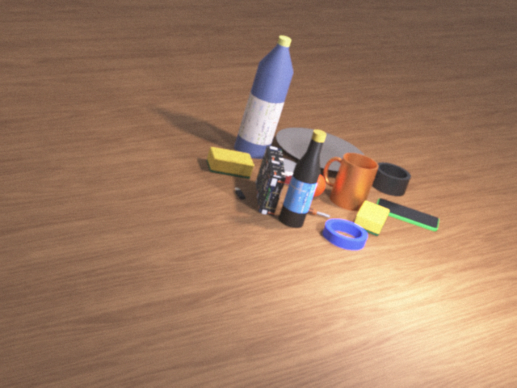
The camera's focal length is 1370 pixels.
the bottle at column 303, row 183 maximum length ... 0.24 m
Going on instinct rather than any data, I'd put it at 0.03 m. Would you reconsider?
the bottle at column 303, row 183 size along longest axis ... 0.24 m
